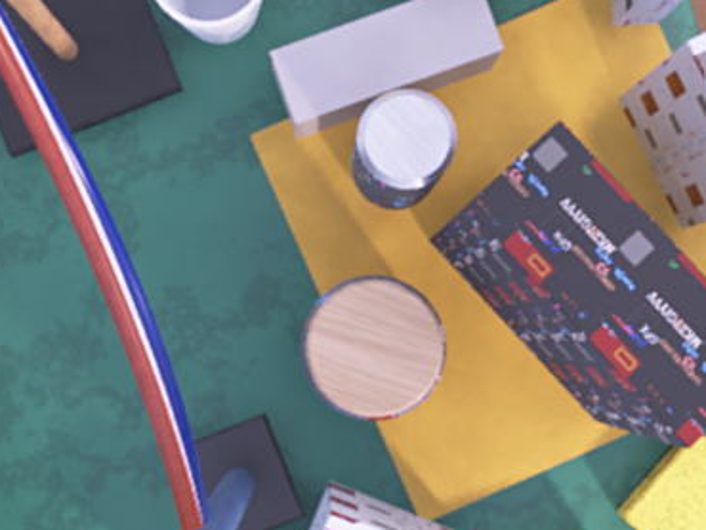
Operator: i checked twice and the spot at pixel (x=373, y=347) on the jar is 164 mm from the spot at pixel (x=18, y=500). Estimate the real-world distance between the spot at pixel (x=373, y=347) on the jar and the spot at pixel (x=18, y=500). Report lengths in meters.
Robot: It comes to 0.164 metres.
